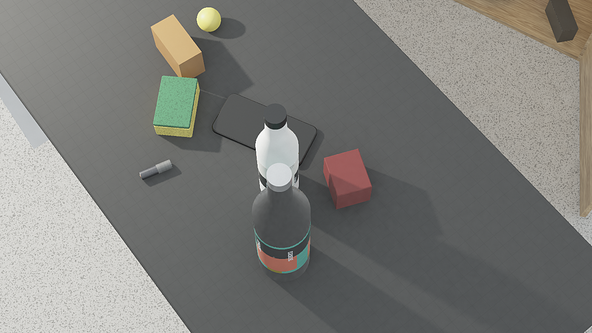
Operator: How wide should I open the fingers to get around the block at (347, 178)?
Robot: 0.06 m.
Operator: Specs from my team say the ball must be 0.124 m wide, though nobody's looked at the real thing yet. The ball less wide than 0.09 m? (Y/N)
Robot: Y.
